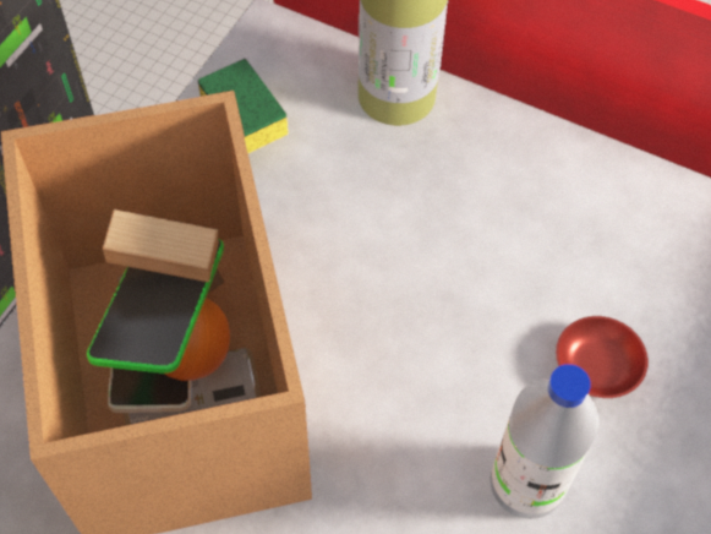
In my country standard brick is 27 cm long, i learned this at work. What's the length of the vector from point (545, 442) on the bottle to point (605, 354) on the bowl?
24 cm
